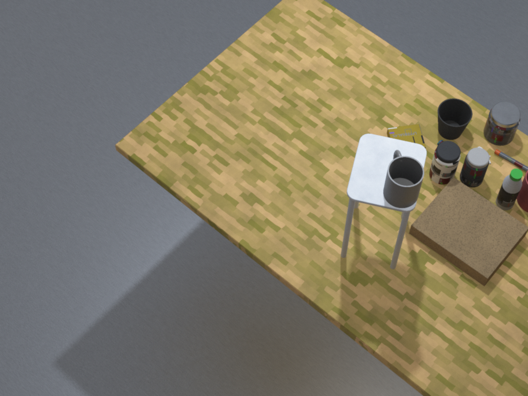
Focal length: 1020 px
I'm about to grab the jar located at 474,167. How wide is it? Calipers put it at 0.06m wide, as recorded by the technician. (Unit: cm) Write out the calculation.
Physical span: about 6.0 cm (as stated)
There's nothing to calculate: the width is 6.0 cm.
